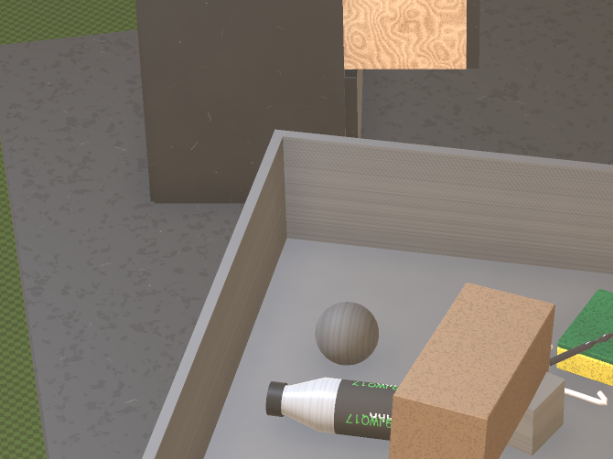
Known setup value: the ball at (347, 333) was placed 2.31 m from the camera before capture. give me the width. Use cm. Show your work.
Distance ≈ 231.0 cm (your figure)
Opposite edges: (324, 355), (369, 311)
Apparent size = √((369 - 324)² + (355 - 311)²) = 63 px
Focal length ≈ 2760 px
Real size = distance · apparent size / focal length = 231.0 · 63 / 2760 = 5.3 cm
